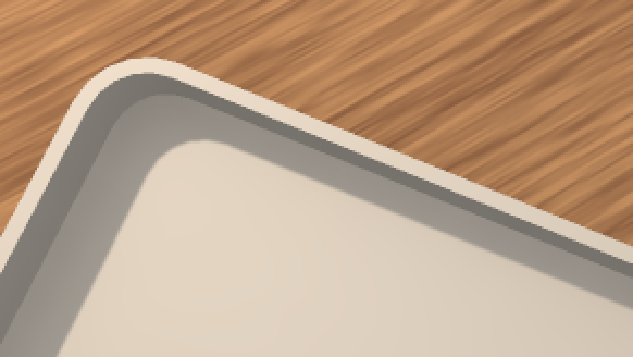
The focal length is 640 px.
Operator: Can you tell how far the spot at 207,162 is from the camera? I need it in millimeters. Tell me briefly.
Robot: It's 140mm away.
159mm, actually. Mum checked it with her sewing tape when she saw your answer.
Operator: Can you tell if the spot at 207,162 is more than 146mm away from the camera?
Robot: yep
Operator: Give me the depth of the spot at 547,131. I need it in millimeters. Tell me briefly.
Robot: That's 157mm.
